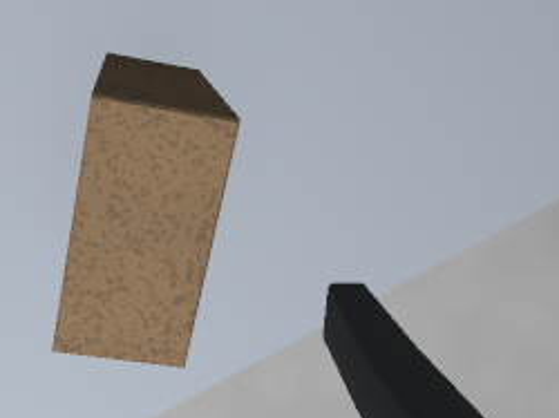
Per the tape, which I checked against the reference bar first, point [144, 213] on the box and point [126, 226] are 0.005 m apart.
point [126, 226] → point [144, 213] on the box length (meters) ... 0.005
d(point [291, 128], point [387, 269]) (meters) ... 0.071
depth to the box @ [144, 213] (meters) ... 0.13
